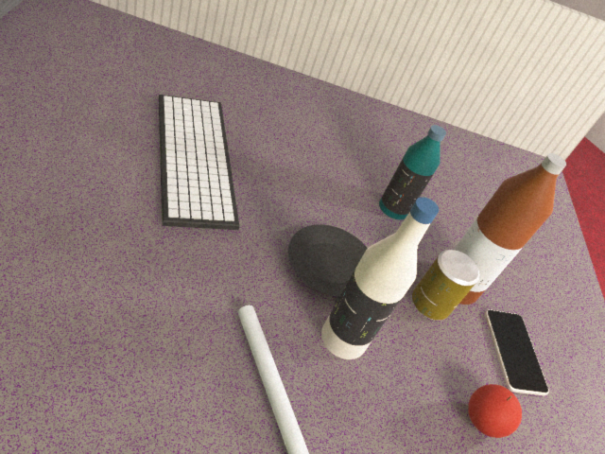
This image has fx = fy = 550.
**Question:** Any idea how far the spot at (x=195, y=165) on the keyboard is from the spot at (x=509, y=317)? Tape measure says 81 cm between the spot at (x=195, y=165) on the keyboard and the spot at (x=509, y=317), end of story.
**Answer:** 81 cm

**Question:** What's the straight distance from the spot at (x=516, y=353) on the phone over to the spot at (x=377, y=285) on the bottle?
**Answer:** 47.7 cm

